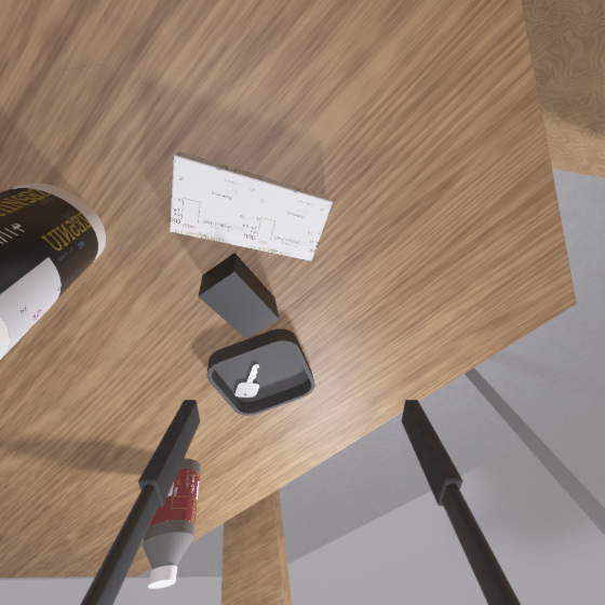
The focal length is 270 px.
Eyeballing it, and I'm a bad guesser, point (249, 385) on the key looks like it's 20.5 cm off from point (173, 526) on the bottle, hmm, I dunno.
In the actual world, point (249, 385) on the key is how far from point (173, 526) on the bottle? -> approx. 21.2 cm
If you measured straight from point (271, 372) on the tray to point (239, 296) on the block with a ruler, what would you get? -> approx. 14.7 cm
